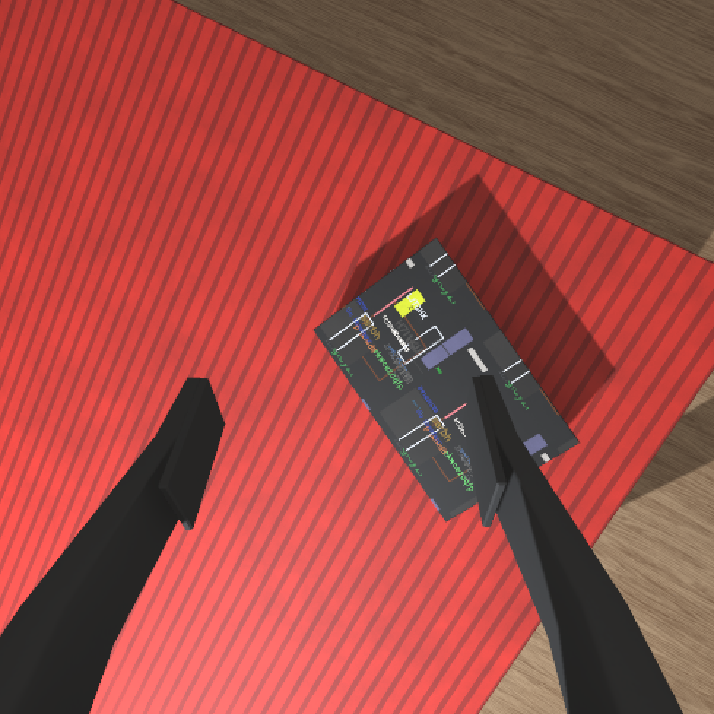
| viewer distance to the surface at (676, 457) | 99.8 cm |
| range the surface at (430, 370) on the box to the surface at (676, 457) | 96.9 cm |
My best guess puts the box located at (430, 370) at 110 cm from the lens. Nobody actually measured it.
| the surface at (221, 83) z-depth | 44 cm |
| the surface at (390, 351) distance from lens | 37.2 cm |
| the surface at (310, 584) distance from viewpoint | 45.4 cm |
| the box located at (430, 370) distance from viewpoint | 36.5 cm |
